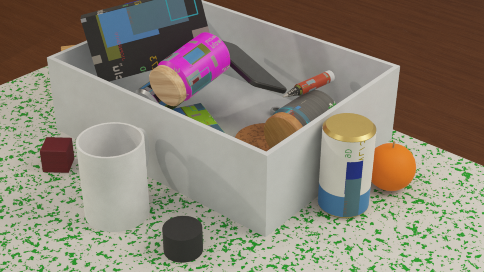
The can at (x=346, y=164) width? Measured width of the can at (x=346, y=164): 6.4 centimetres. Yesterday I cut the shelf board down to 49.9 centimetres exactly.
6.4 centimetres.

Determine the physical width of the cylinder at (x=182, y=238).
Approximately 4.6 centimetres.

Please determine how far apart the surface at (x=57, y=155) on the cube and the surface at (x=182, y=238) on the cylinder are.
Approximately 25.8 centimetres.

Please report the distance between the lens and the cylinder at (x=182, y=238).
Approximately 94 centimetres.

